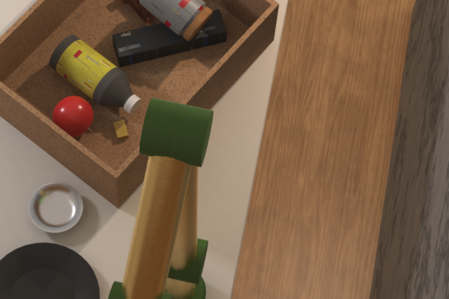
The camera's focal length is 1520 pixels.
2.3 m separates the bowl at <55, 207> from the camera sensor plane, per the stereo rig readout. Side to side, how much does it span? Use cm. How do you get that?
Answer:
Depth = 230.0 cm (your figure)
Opposite edges: (28, 207), (83, 207)
Apparent size = 83 - 28 = 55 px
Actual size = depth * apparent size / focal length = 230.0 * 55 / 1520 = 8.3 cm
